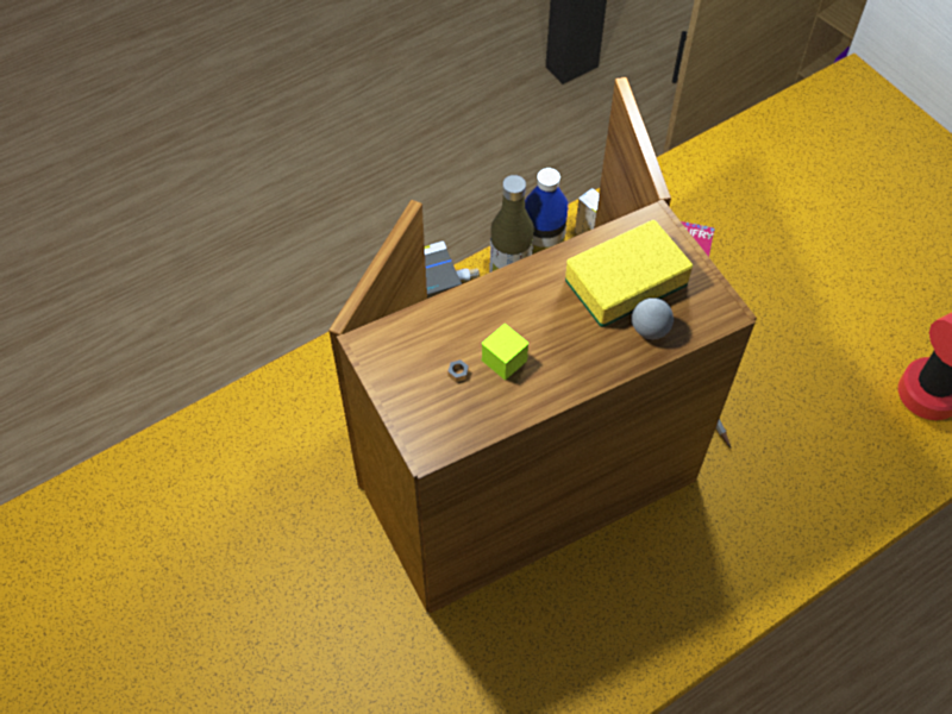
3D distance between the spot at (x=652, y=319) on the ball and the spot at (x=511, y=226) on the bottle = 43.7 centimeters.
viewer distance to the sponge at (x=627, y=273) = 121.1 centimeters.
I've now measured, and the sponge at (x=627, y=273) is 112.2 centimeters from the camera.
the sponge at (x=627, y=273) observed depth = 112.2 centimeters.
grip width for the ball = 3.8 centimeters.
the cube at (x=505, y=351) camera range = 107.5 centimeters.
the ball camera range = 109 centimeters.
